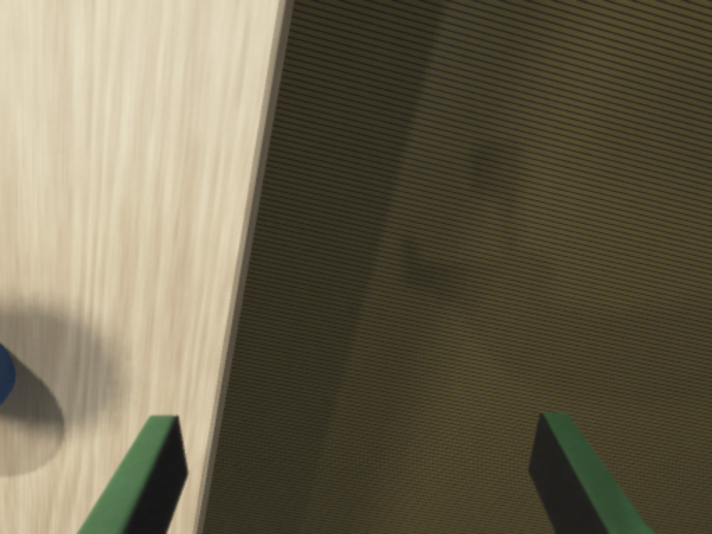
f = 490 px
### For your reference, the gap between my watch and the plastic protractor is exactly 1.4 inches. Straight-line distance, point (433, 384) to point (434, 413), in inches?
3.2

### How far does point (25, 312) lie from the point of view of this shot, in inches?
8.2

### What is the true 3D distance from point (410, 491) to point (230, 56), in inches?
49.4

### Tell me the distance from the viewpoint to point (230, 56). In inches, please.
6.8

